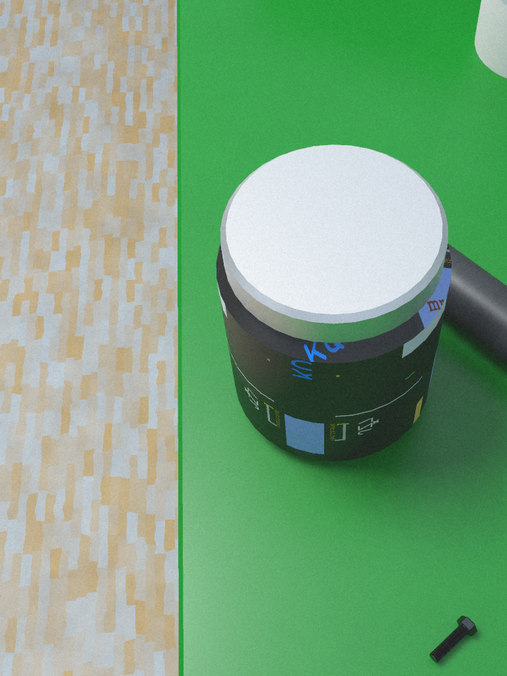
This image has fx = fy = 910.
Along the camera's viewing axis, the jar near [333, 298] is 27.3 centimetres out.
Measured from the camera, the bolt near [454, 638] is 31 centimetres away.
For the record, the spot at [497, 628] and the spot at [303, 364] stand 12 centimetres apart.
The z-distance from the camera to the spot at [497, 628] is 31.9 centimetres.
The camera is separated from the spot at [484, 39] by 46 centimetres.
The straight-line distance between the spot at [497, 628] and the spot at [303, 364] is 12 centimetres.
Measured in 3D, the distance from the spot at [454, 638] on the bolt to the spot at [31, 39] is 166.9 centimetres.
